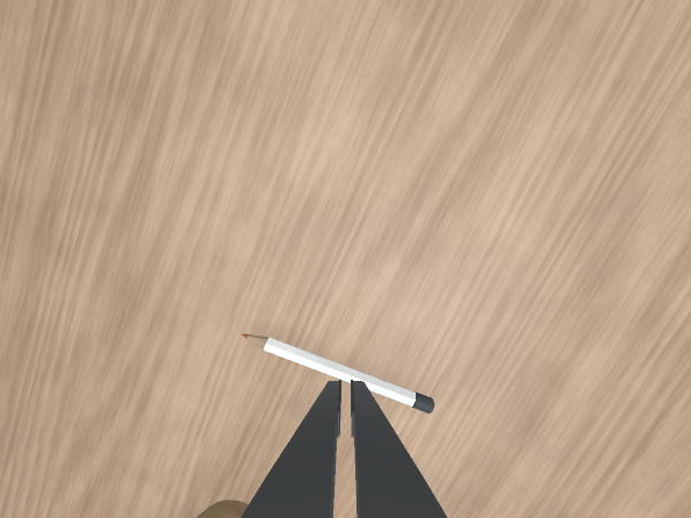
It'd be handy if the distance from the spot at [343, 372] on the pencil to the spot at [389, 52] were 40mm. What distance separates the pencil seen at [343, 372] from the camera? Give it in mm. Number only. 153
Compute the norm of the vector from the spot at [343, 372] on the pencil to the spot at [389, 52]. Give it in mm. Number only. 158
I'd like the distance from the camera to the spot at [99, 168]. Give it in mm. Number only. 146
